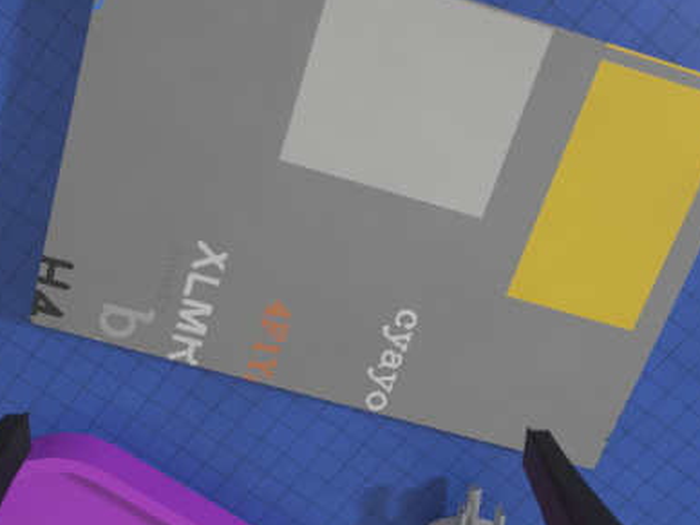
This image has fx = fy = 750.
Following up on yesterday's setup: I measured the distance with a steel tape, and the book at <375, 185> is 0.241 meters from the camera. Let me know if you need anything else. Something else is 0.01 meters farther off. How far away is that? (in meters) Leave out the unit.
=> 0.251
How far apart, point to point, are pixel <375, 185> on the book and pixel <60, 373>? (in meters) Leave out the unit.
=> 0.141
